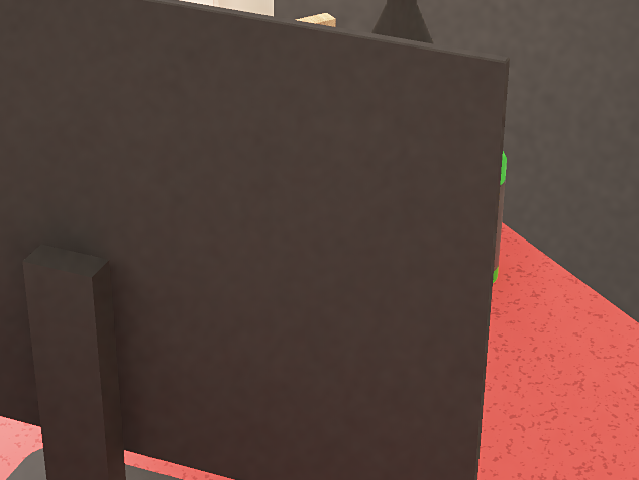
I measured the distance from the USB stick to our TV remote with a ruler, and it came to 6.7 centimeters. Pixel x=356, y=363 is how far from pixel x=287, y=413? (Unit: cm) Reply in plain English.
The straight-line distance between pixel x=287, y=413 and pixel x=356, y=363 is 7.9 centimeters.
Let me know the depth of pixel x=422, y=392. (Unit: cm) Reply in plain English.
The depth of pixel x=422, y=392 is 103.1 centimeters.
